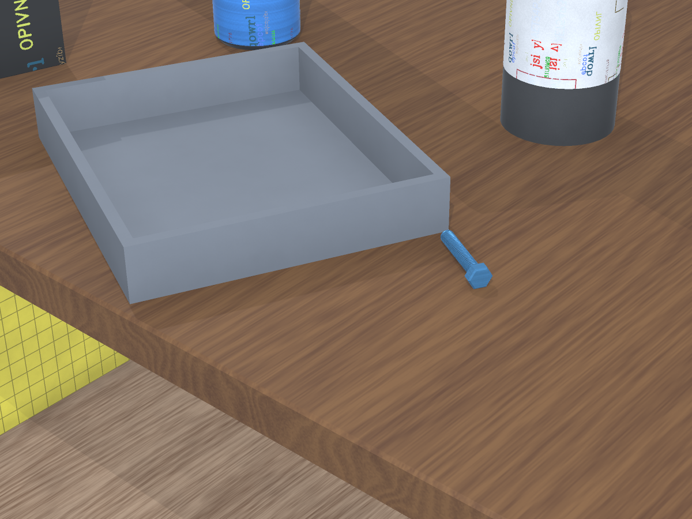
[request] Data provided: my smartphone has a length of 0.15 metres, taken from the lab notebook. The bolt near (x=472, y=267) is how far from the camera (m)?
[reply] 0.72 metres
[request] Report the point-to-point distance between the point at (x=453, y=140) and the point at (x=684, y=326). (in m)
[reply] 0.24 metres
